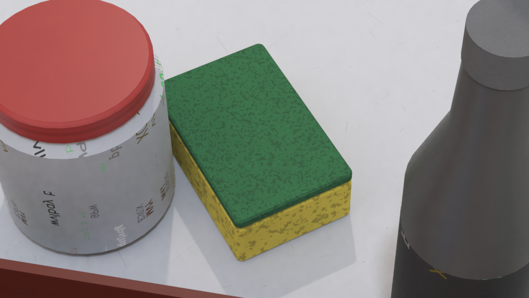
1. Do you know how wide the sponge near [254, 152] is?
Roughly 7.2 cm.
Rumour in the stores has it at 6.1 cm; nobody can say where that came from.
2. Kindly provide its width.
The sponge near [254, 152]: about 7.2 cm.
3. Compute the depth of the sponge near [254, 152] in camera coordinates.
I'd say 67.7 cm.
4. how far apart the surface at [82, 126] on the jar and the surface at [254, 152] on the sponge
About 10.7 cm.
